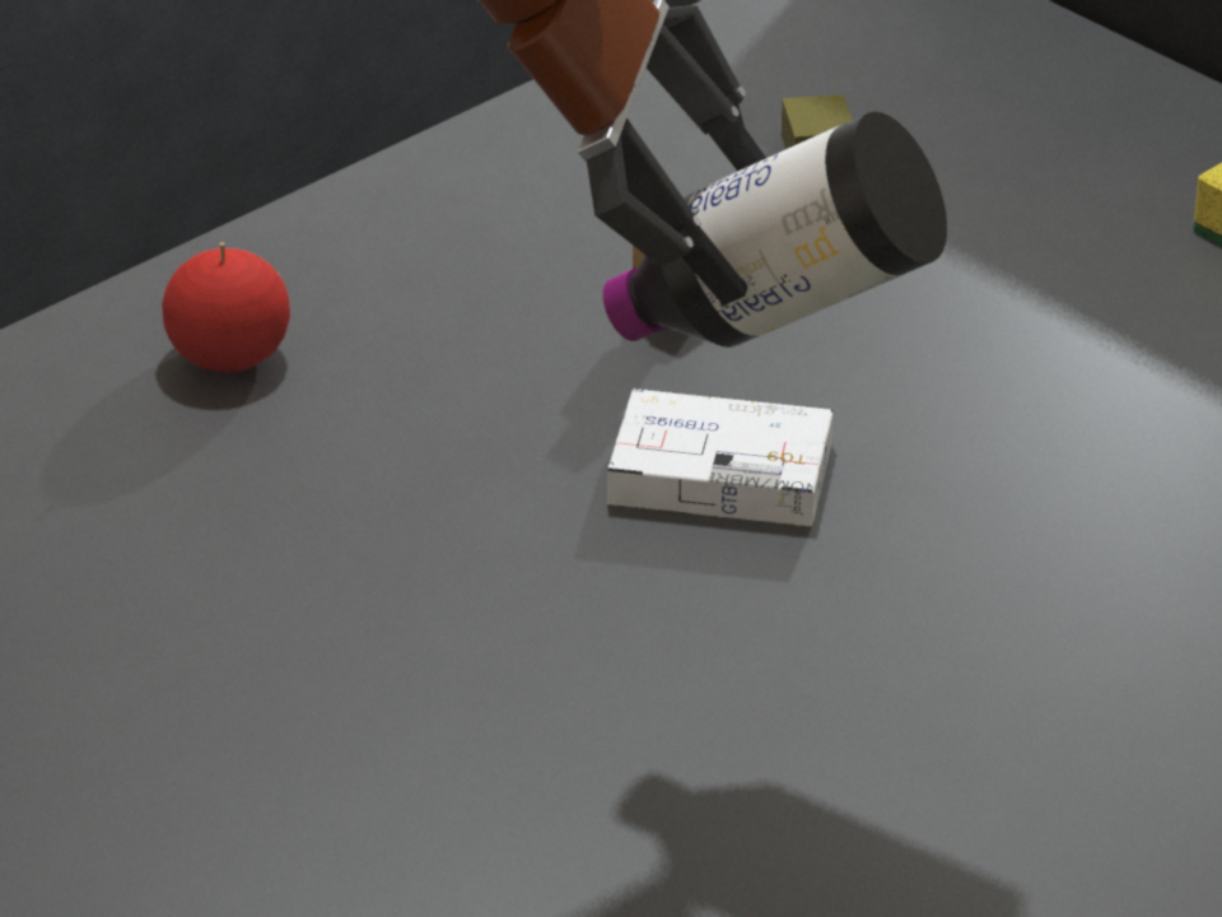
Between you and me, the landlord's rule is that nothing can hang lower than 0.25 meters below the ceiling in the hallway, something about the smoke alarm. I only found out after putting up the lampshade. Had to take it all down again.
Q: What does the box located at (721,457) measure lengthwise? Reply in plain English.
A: 0.1 meters or so.
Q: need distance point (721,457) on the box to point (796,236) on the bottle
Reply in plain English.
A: My estimate is 0.3 meters.
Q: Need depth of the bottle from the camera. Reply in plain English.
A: Depth: 1.76 meters.
